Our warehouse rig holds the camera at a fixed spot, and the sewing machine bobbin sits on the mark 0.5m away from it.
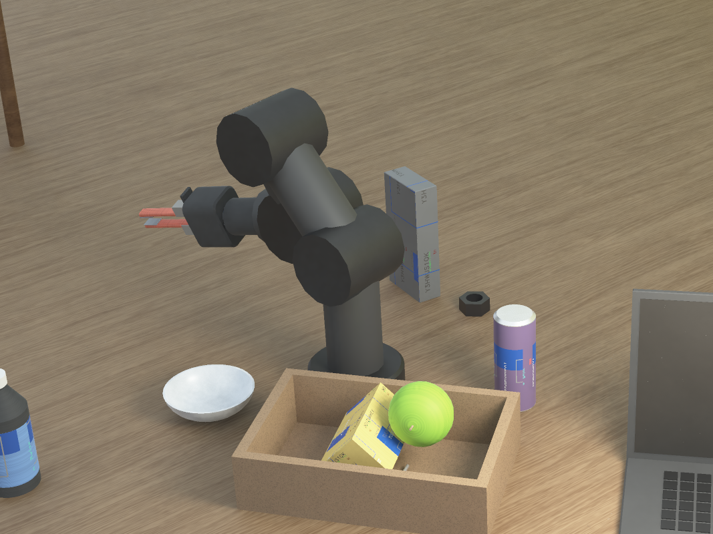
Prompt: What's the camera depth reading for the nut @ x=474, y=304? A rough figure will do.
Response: 2.1m

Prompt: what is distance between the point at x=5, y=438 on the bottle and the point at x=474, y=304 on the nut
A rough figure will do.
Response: 0.7m

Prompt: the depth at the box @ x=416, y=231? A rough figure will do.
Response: 2.1m

